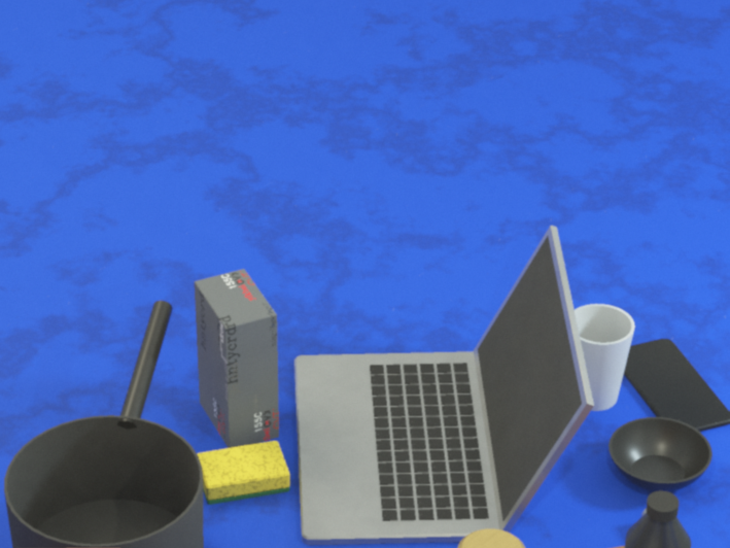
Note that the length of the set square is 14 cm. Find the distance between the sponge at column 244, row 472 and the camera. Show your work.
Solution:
True size ≈ 9.1 cm
Edge pixels: (203, 479), (286, 465)
Size in pixels = √((286 − 203)² + (479 − 465)²) = 84 px
Focal length ≈ 2240 px
Distance from the camera = focal length × true size / size in pixels = 2240 × 9.1 / 84 = 242.7 cm
